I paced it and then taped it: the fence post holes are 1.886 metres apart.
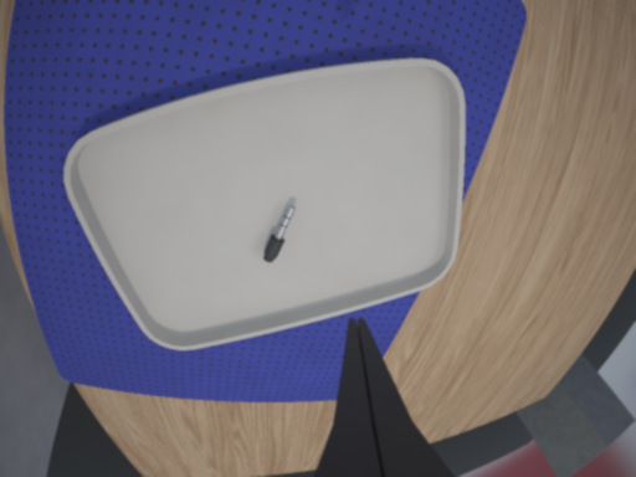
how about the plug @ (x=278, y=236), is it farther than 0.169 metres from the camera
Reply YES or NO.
YES.
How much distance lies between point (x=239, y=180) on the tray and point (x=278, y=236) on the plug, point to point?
0.054 metres.
